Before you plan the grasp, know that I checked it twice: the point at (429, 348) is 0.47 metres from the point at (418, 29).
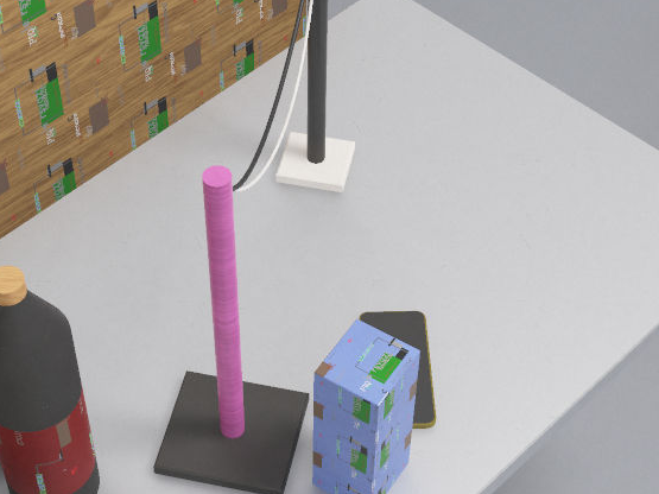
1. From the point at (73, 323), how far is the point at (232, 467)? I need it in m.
0.24 metres
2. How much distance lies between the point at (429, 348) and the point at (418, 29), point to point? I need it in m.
0.47 metres
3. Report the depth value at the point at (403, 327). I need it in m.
1.42 metres
